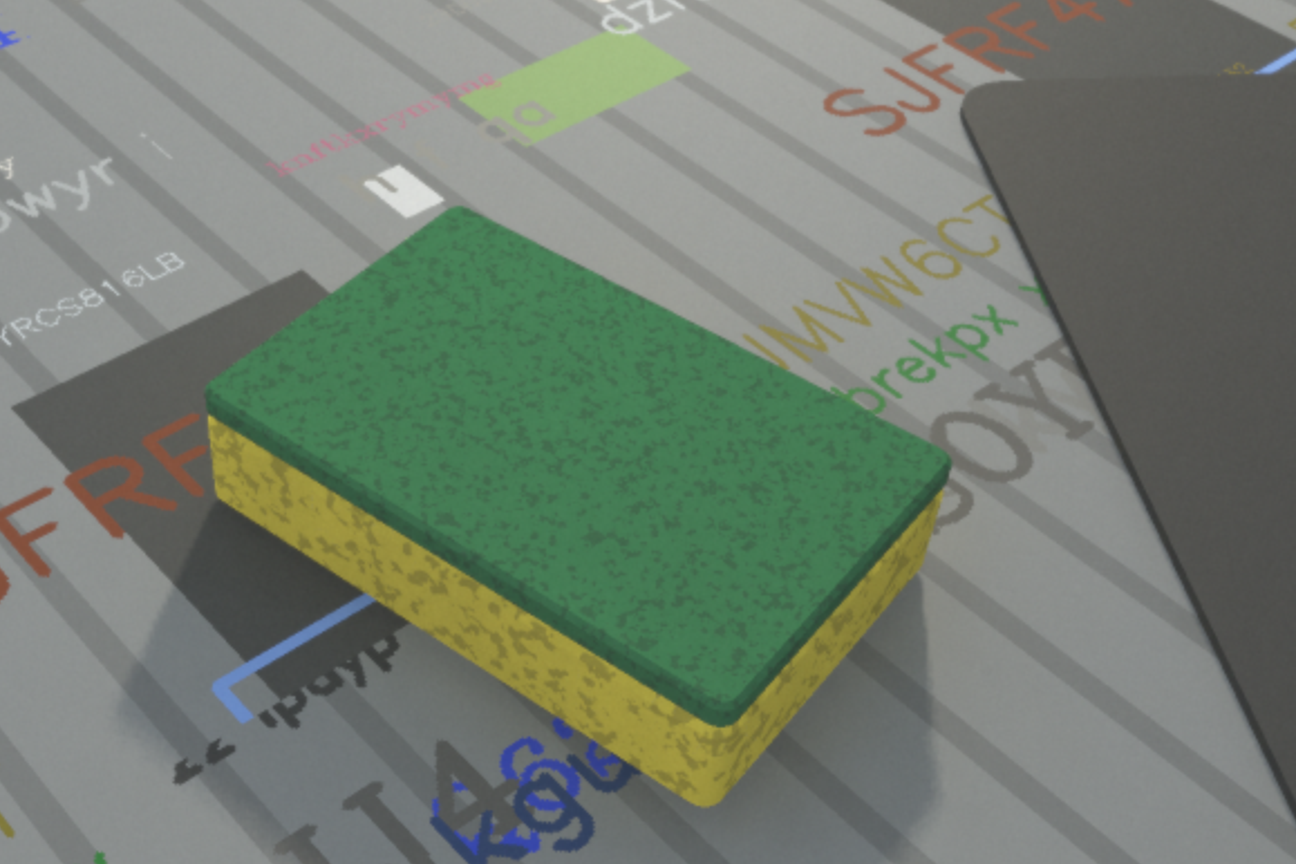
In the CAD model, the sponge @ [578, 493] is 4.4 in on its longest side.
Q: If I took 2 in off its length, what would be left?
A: 2.4 in.
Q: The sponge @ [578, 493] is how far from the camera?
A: 11.7 in.
